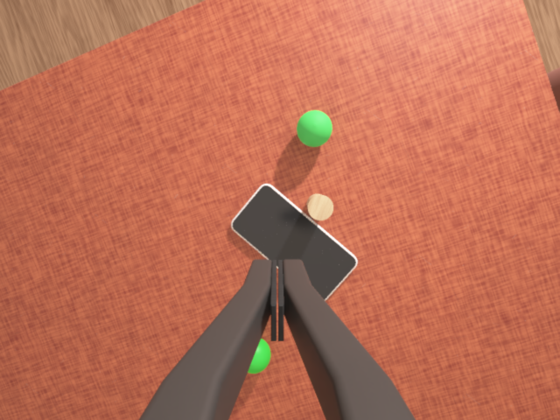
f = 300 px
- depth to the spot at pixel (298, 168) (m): 0.367
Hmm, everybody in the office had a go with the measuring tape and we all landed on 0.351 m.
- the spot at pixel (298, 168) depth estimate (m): 0.351
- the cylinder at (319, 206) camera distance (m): 0.273
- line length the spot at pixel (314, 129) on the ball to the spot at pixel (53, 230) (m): 0.342
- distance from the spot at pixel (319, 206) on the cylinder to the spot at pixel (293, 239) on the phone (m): 0.086
